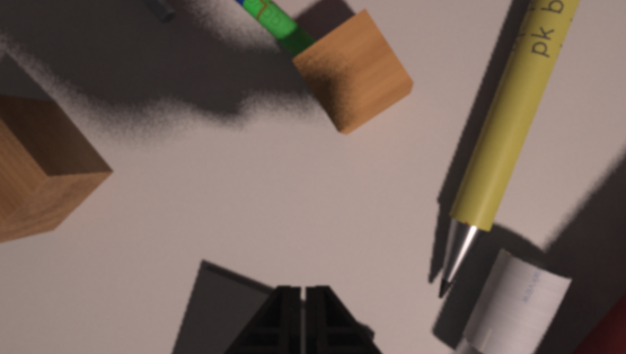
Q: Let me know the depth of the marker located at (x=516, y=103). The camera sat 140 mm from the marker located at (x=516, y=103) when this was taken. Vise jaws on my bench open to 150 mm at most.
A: 140 mm
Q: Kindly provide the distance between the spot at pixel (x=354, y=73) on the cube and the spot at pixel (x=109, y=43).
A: 96 mm
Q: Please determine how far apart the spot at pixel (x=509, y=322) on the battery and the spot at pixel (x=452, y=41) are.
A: 88 mm
